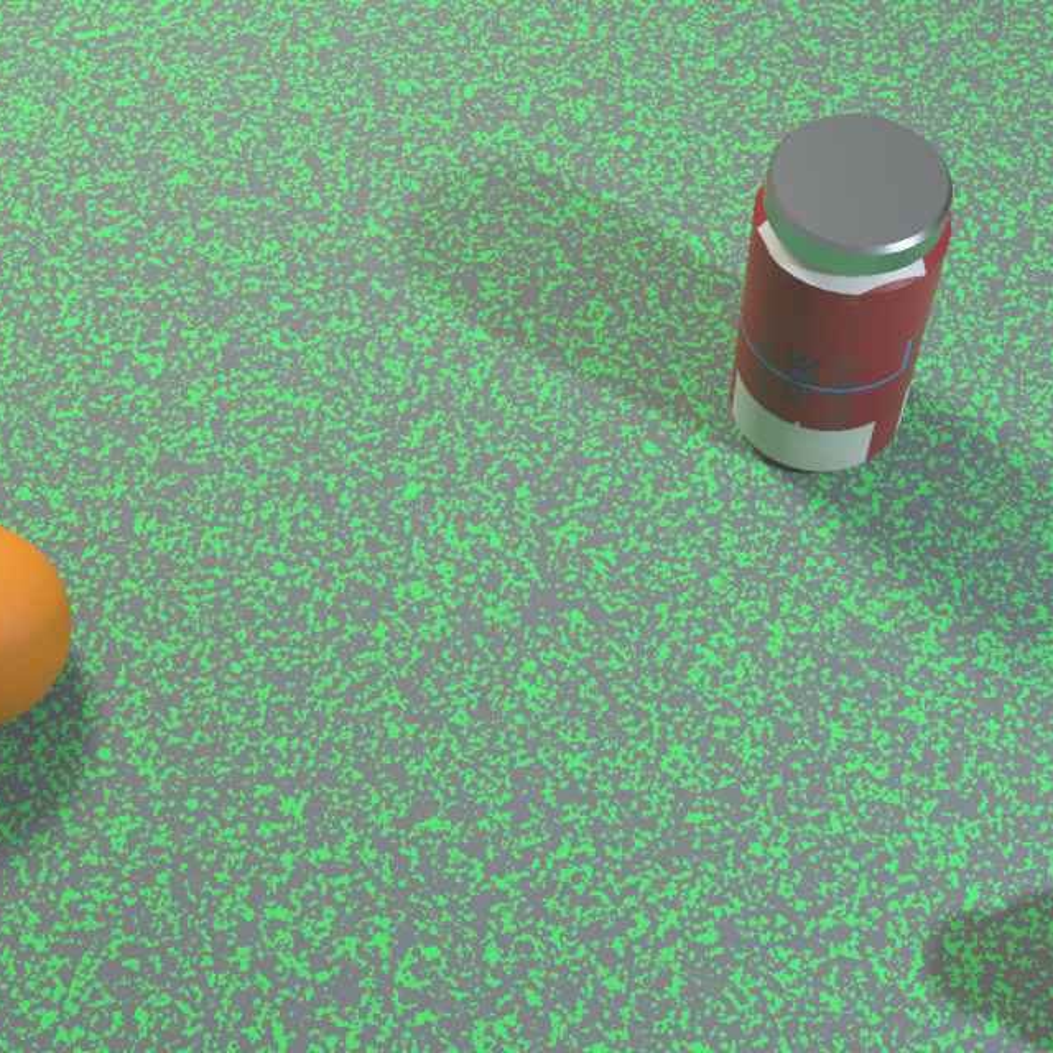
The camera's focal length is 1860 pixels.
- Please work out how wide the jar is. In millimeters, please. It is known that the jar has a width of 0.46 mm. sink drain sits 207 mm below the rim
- It looks closer to 68 mm, so I'd double-check that 0.46 mm.
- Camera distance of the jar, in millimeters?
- 648 mm
